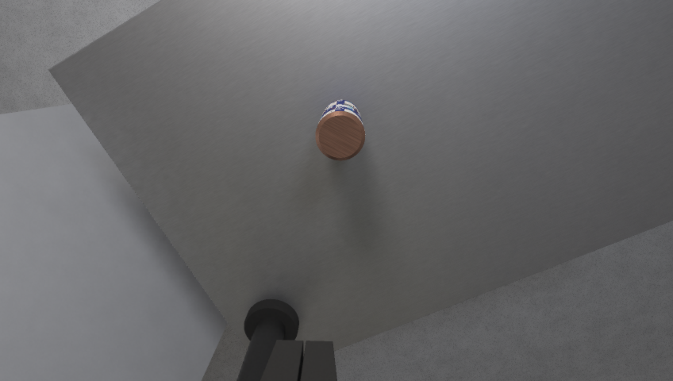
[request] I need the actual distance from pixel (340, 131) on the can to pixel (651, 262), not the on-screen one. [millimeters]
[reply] 1629
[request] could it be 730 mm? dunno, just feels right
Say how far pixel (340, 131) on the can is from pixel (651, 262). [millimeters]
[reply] 1629
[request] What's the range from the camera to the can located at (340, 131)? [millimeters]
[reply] 385
